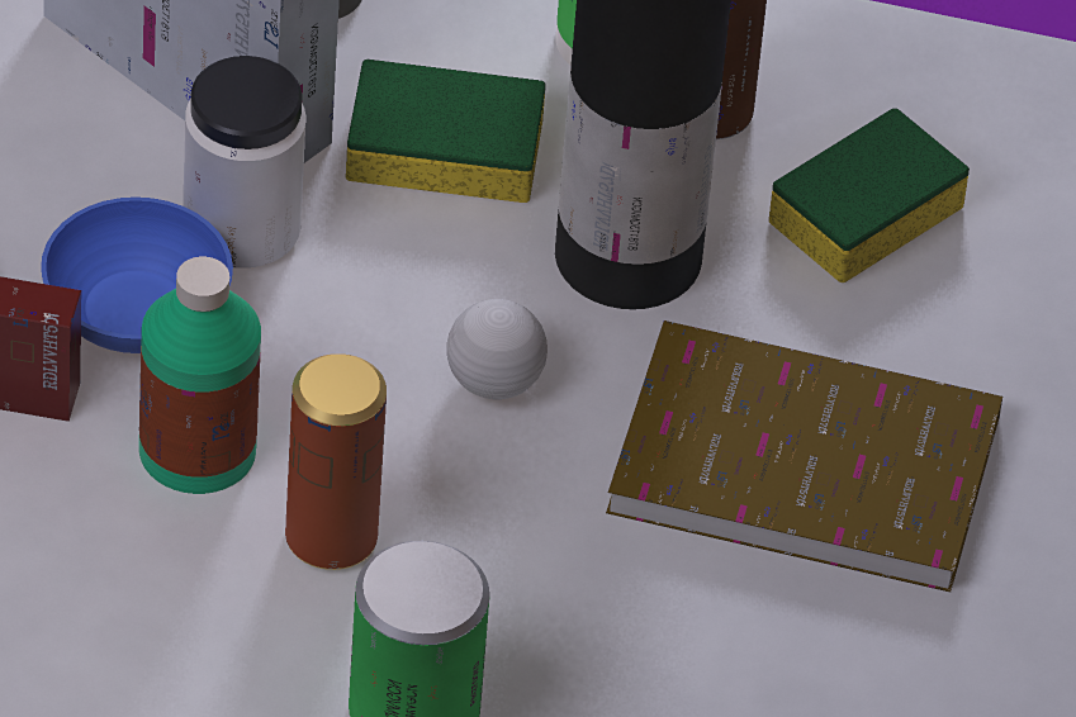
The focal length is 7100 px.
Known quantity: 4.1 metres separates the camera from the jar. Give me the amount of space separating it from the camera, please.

4.1 metres

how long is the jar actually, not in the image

0.13 metres

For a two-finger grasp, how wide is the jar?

0.07 metres

